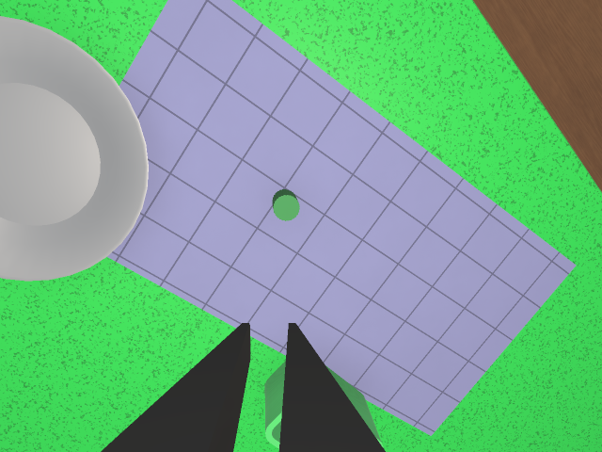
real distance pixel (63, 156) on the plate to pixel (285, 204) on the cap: 0.18 m
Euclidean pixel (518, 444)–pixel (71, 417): 0.47 m
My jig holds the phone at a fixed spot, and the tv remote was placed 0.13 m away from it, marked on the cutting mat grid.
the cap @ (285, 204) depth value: 0.3 m
